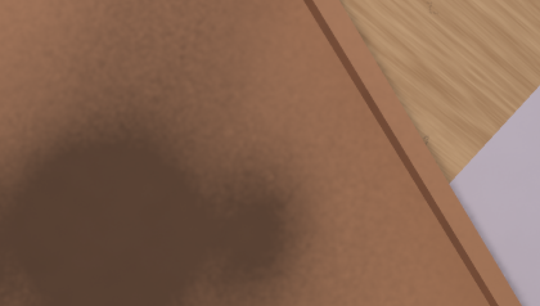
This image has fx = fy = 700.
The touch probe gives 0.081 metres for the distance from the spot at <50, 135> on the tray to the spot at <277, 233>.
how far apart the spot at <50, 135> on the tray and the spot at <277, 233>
The stated value is 0.081 metres.

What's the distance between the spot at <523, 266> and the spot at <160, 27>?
Straight line: 0.15 metres.

